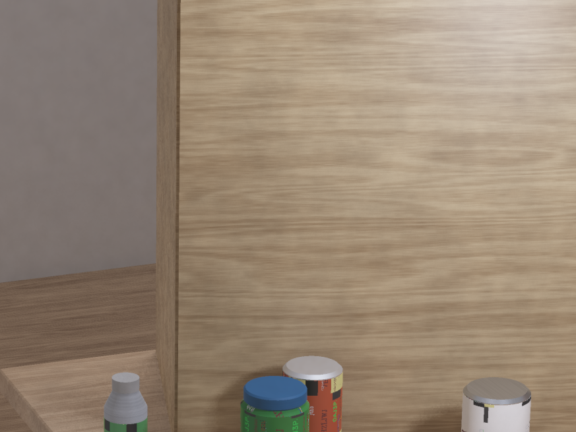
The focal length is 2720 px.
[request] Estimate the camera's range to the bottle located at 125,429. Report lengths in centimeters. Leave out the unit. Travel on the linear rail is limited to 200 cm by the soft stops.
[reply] 296
